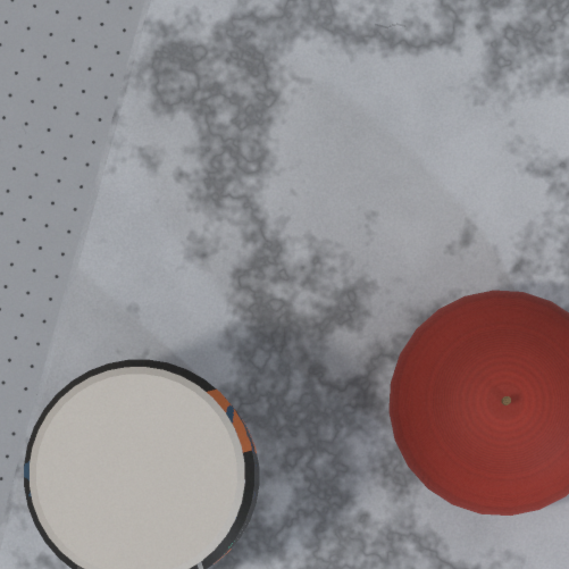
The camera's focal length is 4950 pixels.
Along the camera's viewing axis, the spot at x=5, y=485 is 2.19 meters out.
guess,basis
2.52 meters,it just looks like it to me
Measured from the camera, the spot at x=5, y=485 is 2.19 meters away.
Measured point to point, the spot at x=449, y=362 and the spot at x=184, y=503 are 0.12 meters apart.
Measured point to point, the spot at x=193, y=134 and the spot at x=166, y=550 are 0.19 meters apart.
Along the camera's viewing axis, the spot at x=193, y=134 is 1.51 meters out.
